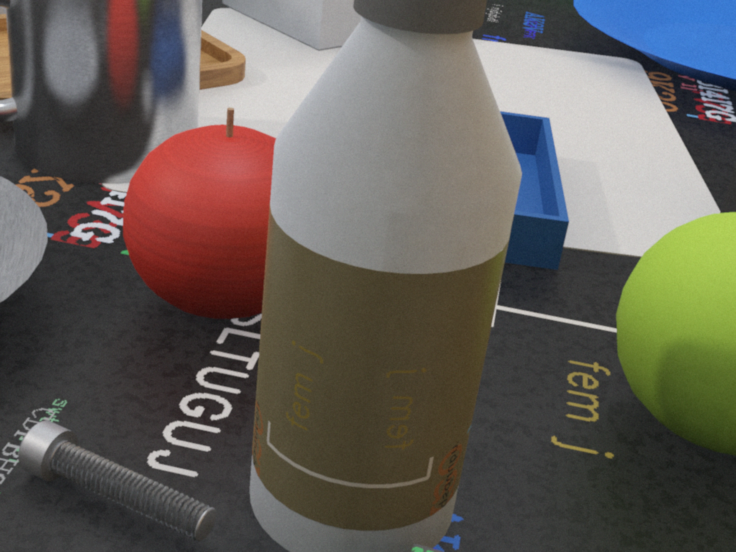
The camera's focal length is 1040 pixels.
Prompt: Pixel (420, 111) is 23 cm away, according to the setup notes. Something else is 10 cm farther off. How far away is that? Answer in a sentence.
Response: That would be 33 cm.

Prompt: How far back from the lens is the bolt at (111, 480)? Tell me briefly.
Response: Depth: 29 cm.

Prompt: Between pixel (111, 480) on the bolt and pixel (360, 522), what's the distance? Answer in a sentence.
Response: It comes to 7 cm.

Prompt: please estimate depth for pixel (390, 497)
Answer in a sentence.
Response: It's 27 cm away.

